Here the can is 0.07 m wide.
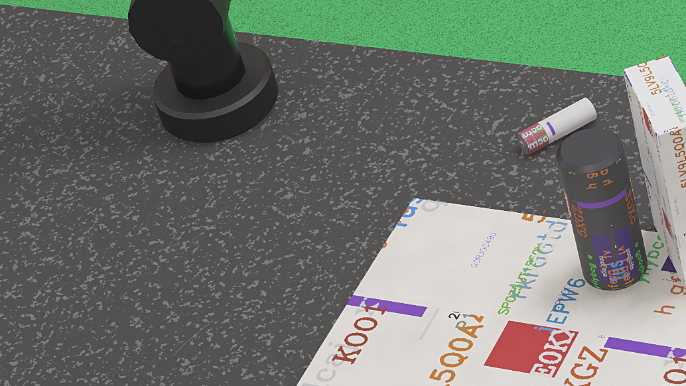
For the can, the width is 0.07 m.
